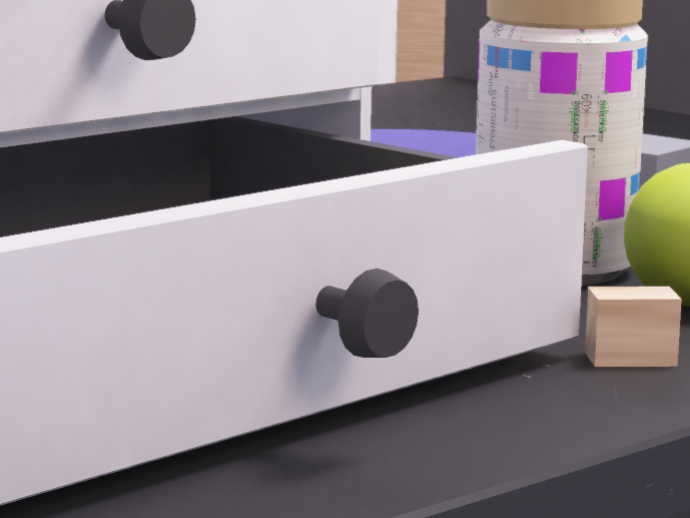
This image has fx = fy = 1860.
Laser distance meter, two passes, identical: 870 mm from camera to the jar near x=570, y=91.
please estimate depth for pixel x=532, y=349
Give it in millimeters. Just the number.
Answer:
759
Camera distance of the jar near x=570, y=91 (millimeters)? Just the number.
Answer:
870
